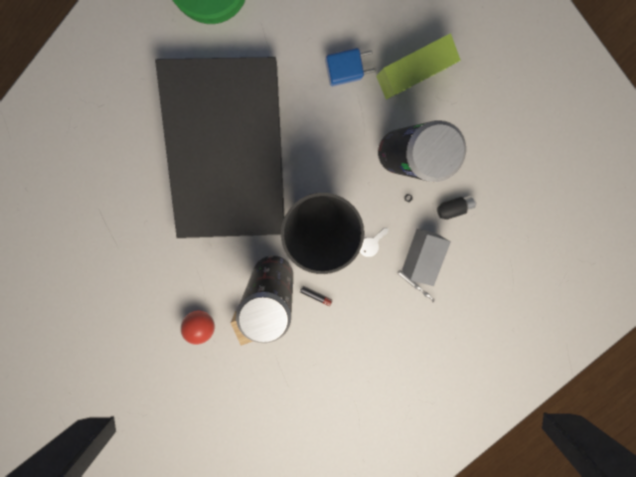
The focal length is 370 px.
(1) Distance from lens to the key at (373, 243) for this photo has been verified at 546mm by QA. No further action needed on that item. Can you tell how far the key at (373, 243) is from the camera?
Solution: 546mm
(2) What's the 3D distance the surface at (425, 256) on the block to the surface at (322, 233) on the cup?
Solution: about 150mm
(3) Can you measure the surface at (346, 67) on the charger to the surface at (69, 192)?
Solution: about 416mm
